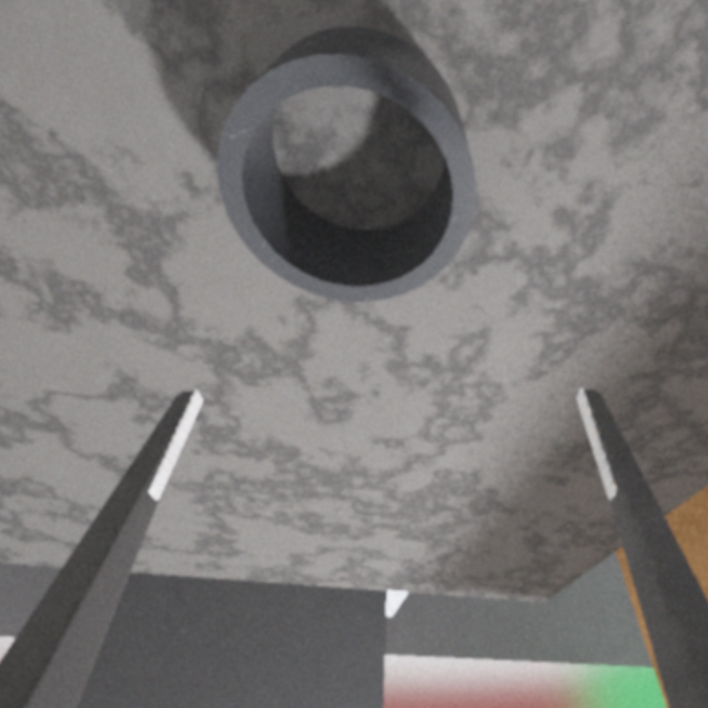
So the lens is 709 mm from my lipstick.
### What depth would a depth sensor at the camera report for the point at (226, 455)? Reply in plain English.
Around 386 mm.

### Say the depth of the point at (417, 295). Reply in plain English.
About 248 mm from the camera.

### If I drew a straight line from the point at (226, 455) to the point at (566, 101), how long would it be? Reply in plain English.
They're about 345 mm apart.

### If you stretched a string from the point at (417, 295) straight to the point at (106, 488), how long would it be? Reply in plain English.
Around 358 mm.

